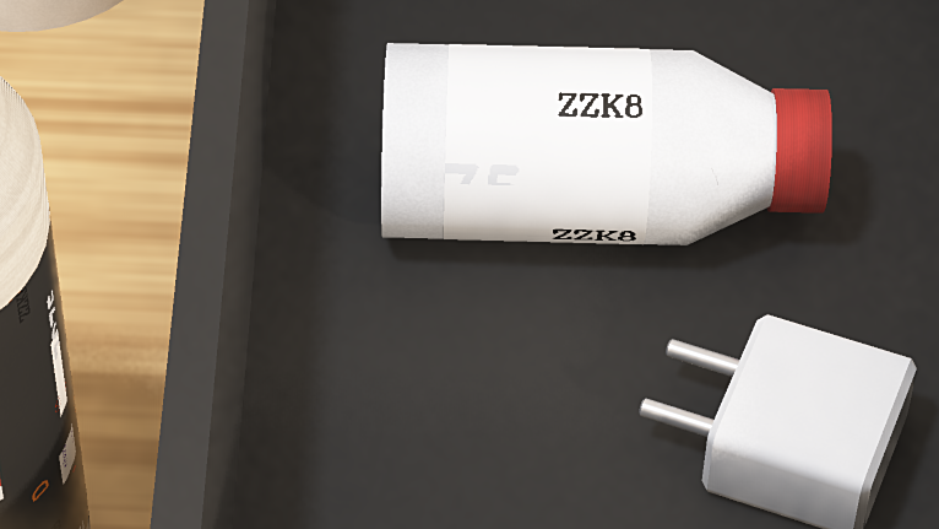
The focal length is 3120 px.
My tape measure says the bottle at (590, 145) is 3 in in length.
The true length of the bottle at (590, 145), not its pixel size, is 3 in.
